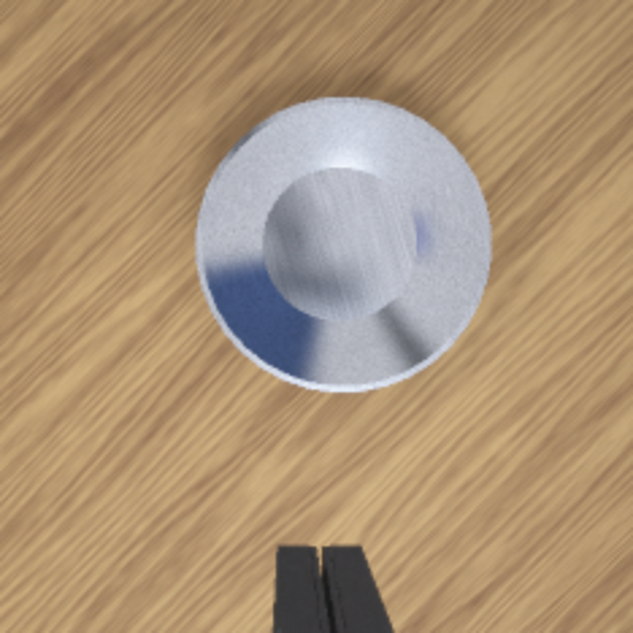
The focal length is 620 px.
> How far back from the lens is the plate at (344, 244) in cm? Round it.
32
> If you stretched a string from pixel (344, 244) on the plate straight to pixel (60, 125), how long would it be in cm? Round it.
16
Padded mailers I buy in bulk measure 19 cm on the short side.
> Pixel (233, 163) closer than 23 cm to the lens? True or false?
False
